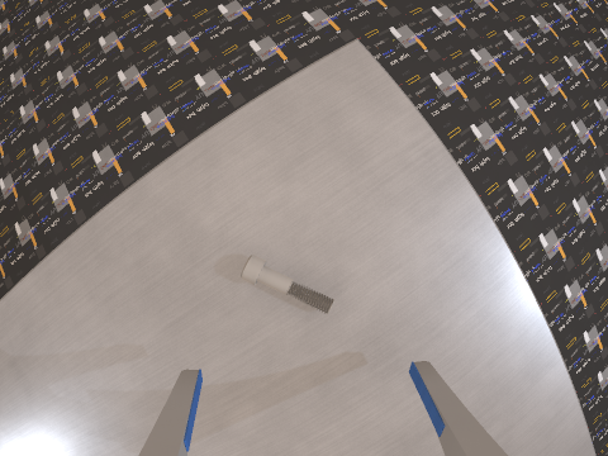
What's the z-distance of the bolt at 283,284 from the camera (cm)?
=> approximately 15.7cm
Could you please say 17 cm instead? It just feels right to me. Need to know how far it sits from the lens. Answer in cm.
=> approximately 15.7cm
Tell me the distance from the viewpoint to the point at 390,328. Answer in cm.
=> approximately 16.5cm
